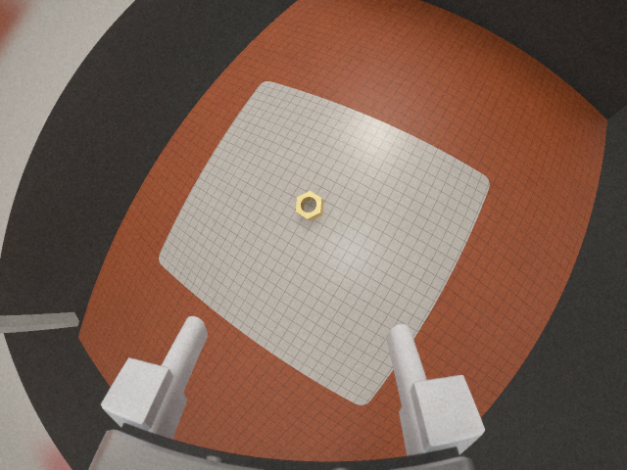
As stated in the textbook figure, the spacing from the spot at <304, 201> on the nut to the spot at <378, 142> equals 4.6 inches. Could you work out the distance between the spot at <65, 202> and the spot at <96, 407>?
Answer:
66.9 inches
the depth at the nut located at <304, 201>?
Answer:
12.2 inches.
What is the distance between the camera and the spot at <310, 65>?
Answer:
The depth is 13.6 inches.
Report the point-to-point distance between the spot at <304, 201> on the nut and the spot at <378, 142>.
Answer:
Straight line: 4.6 inches.
